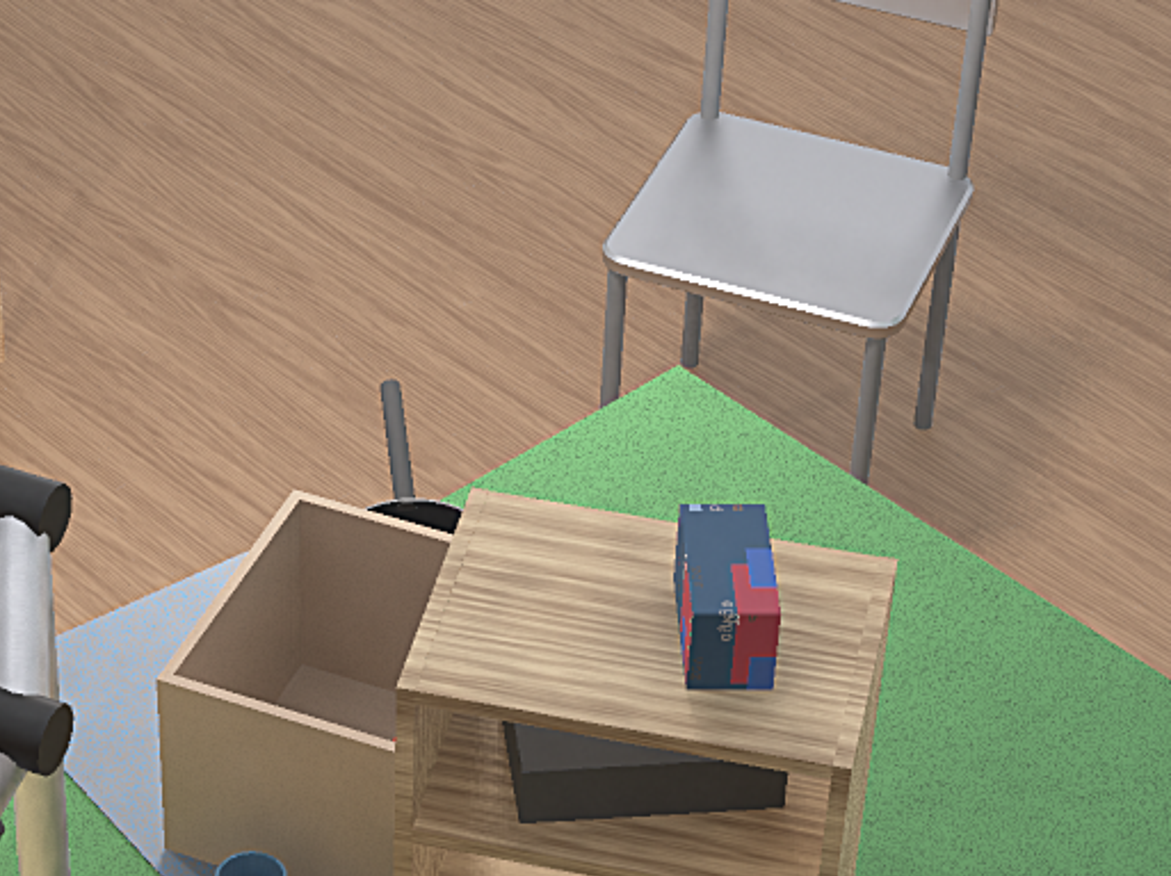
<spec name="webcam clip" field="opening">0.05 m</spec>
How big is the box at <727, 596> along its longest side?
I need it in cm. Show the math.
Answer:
Distance from the camera ≈ 256.7 cm
Edge pixels: (727, 505), (727, 687)
Size in the image = 687 - 505 = 182 px
Focal length ≈ 3400 px
True size = distance from the camera * size in the image / focal length = 256.7 * 182 / 3400 = 13.7 cm
